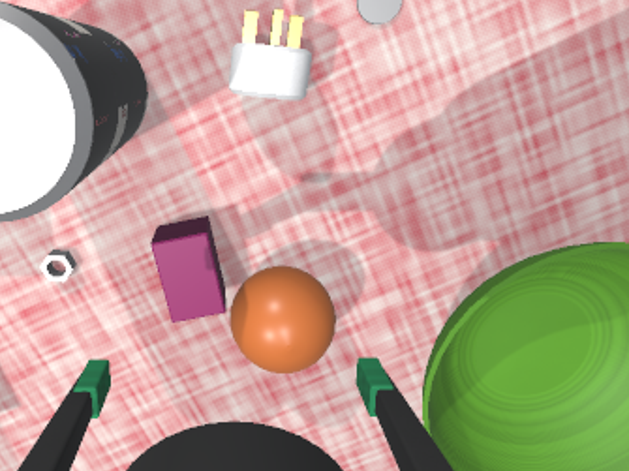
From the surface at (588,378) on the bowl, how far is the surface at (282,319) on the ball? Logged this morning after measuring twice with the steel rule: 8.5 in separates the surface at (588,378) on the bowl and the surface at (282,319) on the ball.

8.5 in

